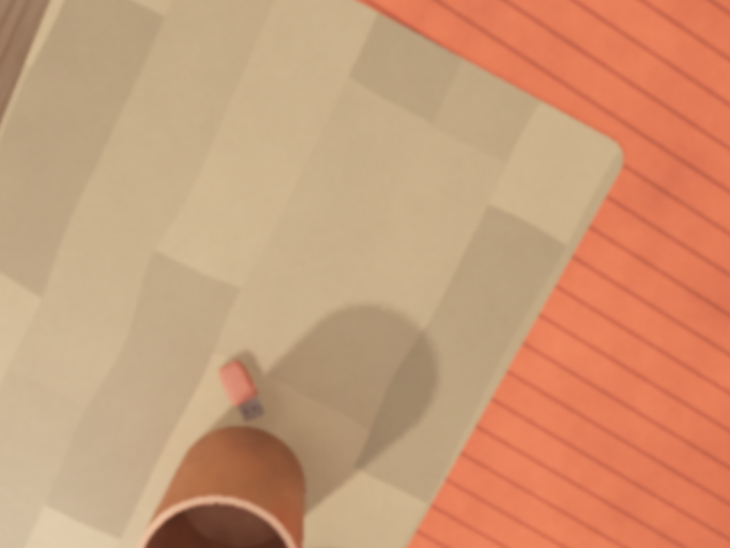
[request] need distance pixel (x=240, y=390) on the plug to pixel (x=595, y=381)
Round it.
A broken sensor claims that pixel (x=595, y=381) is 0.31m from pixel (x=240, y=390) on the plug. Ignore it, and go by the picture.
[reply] Straight line: 0.21m.
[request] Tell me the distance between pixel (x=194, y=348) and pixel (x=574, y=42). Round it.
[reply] approx 0.27m
